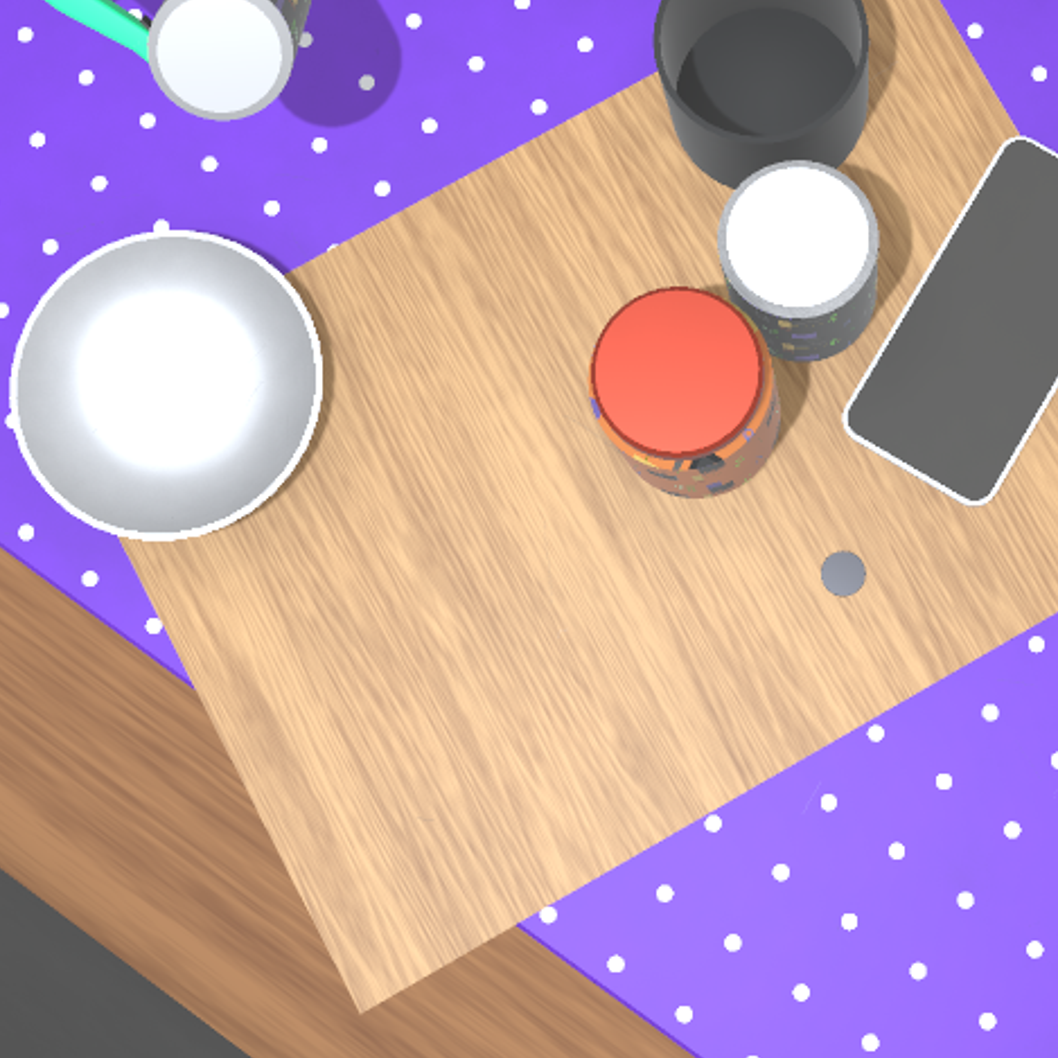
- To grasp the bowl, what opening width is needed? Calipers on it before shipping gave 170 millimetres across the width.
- 170 millimetres.
